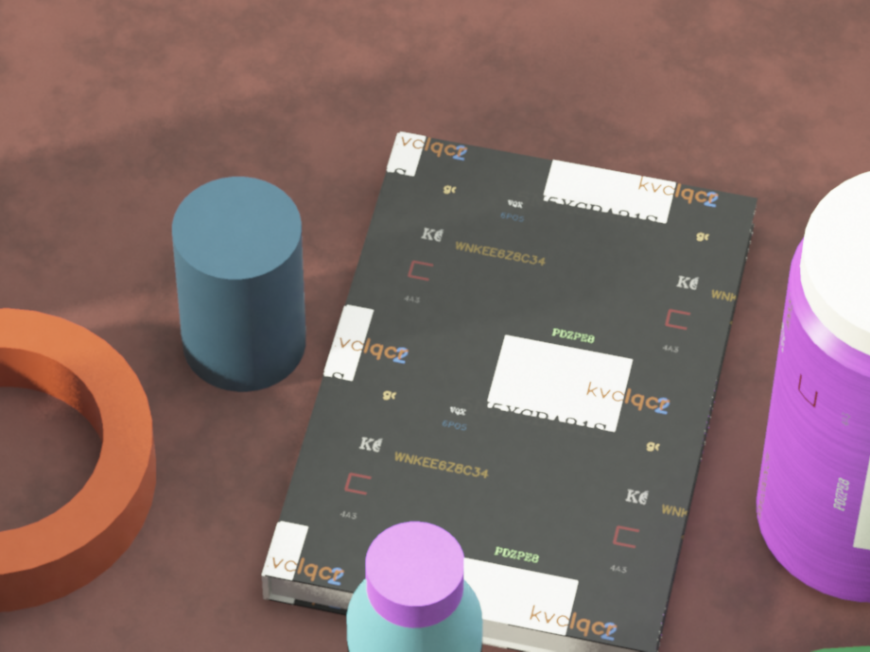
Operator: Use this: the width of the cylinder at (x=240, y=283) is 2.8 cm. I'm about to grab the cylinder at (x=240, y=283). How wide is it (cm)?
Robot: 2.8 cm
